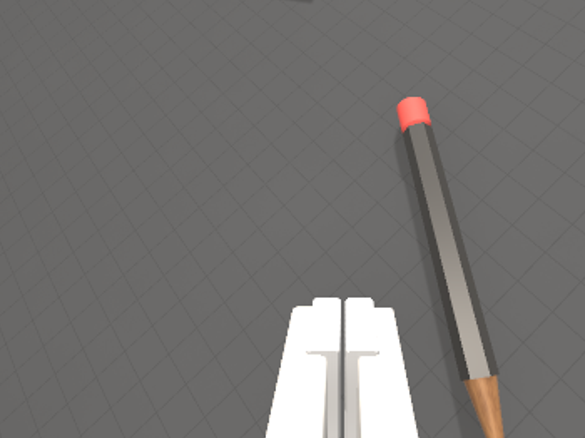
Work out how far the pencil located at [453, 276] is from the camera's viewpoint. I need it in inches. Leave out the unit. 4.3
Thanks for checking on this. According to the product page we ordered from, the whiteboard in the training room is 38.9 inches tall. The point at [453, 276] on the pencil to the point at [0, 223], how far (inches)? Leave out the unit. 6.6
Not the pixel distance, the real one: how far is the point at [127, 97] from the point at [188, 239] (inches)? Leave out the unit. 2.8
